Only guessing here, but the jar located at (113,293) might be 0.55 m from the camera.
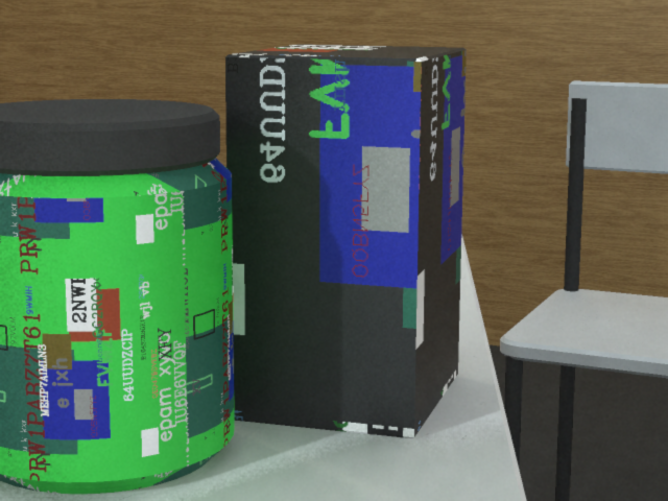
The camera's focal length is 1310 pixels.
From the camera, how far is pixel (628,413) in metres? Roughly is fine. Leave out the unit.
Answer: 3.18
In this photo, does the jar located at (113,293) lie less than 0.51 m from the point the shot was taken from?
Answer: Yes
